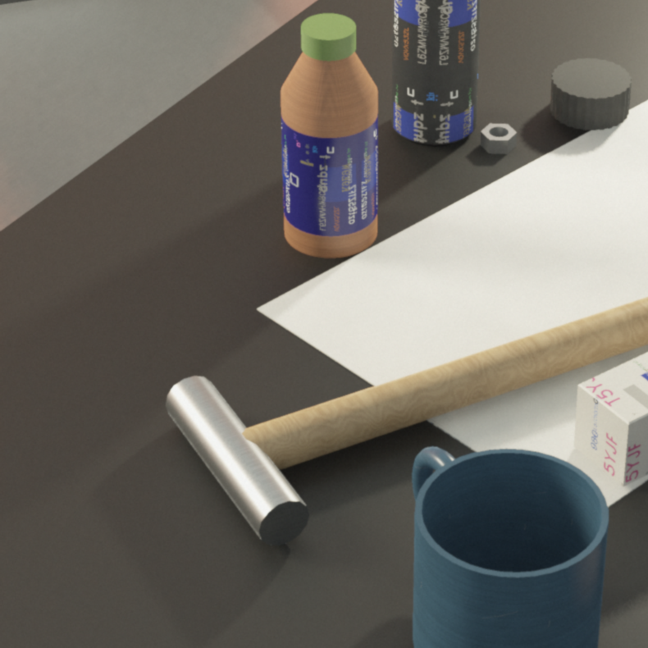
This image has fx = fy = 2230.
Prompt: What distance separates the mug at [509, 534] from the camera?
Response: 105.4 cm

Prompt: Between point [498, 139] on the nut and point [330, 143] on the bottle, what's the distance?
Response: 16.6 cm

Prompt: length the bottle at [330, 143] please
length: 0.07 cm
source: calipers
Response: About 14.2 cm, going by the photo. Is 0.07 cm a typo?

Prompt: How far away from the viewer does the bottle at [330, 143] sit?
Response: 123.5 cm

